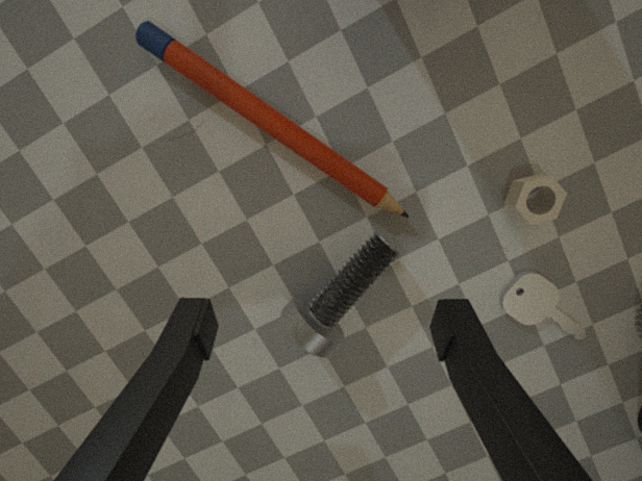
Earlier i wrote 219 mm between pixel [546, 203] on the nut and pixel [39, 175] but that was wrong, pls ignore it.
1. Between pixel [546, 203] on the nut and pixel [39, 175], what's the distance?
Approximately 232 mm
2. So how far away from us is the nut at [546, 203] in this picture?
Approximately 157 mm
